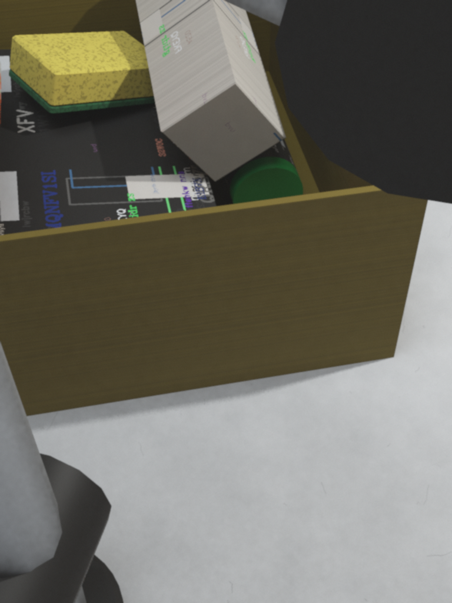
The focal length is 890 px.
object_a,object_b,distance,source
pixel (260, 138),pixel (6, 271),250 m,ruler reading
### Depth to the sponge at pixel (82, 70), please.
713 mm

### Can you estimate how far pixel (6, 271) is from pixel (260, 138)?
I think there's been a mix-up: it looks like 252 mm, not 250 m.

